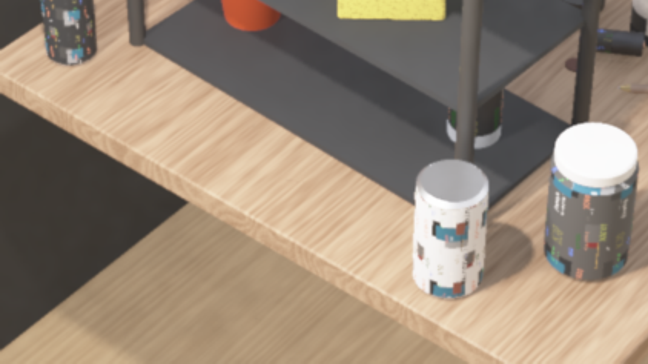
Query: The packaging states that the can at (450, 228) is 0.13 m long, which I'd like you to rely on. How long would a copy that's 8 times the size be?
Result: That comes to 1.04 m.
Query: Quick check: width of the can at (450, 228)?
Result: 0.06 m wide.
